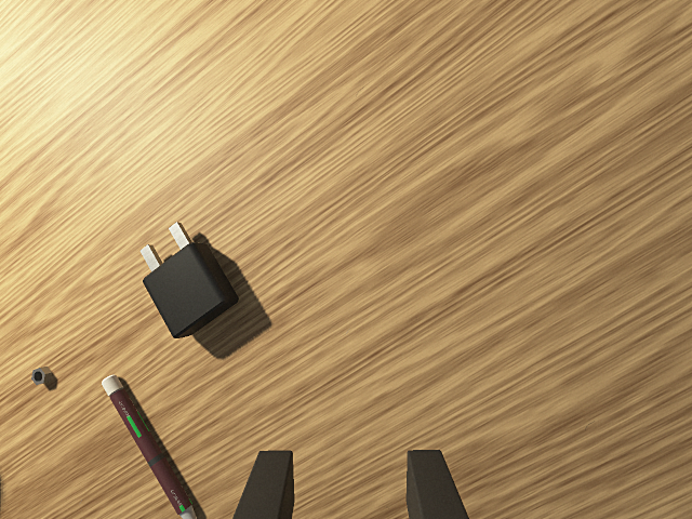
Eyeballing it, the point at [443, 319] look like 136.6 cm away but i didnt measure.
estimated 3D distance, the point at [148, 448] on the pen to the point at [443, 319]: 17.8 cm.
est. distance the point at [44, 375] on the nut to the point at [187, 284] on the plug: 12.1 cm.
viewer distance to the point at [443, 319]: 22.1 cm.
